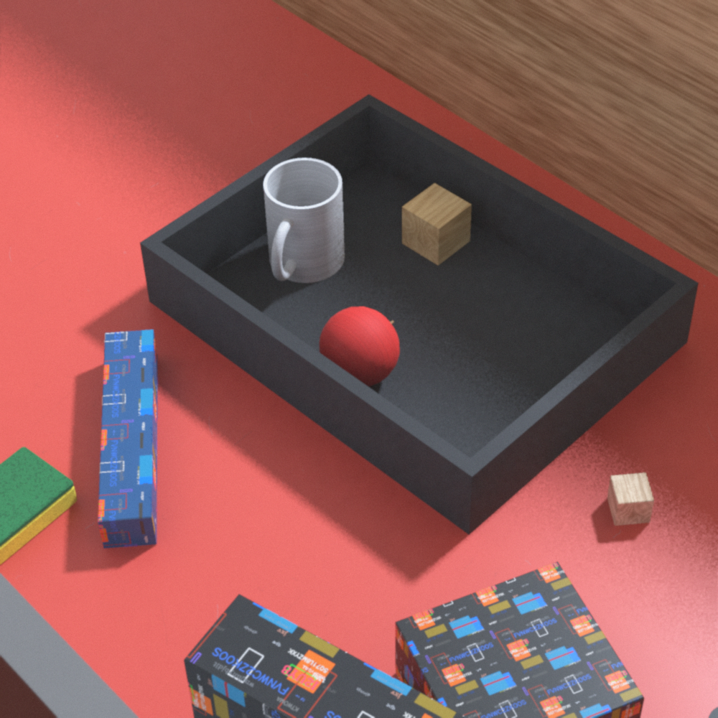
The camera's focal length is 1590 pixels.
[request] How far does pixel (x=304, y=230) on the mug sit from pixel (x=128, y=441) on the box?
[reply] 0.27 meters
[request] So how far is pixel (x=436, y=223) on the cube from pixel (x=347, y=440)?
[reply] 0.25 meters
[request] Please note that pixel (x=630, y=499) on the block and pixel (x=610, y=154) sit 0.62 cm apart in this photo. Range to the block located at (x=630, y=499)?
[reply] 1.28 meters
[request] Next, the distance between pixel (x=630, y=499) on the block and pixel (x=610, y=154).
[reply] Roughly 0.62 meters. The 0.62 cm figure must have the wrong number or unit.
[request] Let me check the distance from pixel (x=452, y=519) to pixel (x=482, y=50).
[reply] 0.76 meters
